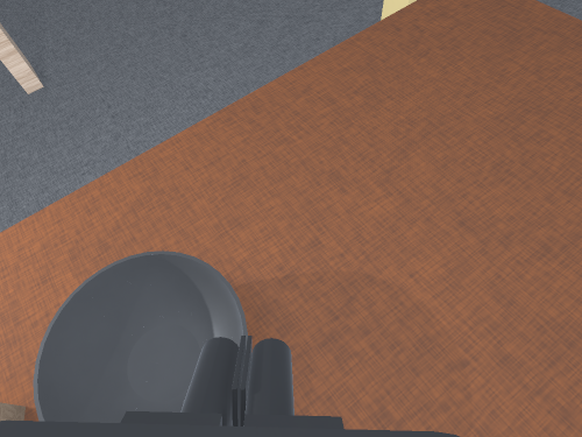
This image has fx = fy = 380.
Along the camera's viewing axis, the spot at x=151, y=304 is 32.3 cm out.
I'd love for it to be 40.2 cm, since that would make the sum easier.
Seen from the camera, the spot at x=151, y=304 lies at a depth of 32.3 cm.
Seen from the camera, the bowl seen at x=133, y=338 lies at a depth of 31.4 cm.
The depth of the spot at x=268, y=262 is 35.1 cm.
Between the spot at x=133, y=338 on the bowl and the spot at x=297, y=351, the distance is 14.1 cm.
